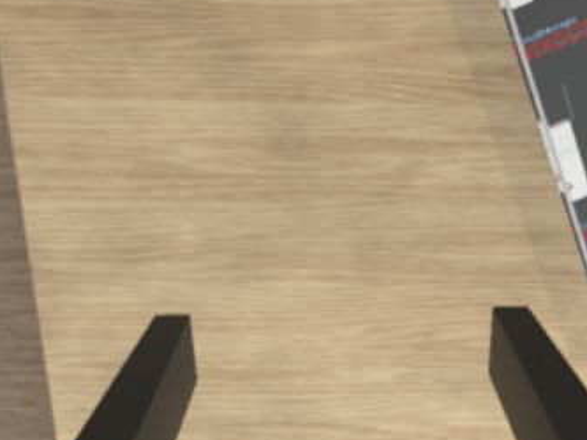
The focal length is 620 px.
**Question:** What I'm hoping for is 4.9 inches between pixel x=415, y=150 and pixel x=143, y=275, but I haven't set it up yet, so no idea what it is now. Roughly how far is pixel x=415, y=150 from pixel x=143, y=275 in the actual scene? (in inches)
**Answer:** 5.7 inches

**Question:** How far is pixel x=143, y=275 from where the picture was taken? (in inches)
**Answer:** 12.3 inches

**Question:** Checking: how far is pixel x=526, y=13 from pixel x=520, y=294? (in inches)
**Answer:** 5.5 inches

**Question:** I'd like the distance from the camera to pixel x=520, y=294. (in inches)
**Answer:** 12.2 inches

